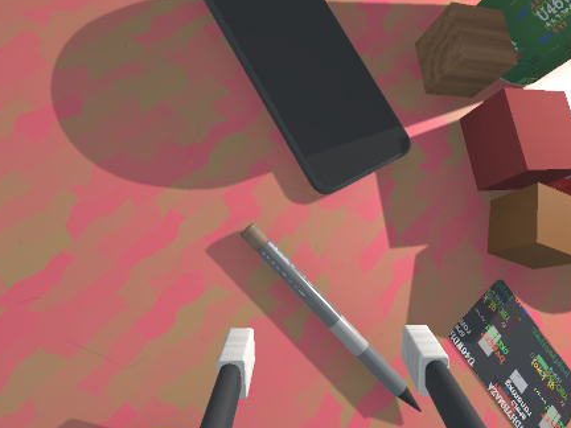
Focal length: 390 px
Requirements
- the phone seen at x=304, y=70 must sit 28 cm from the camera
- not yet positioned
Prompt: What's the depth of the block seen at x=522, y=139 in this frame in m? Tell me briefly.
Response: It's 0.217 m away.

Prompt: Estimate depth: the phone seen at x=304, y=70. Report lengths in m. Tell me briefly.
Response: It's about 0.226 m away.

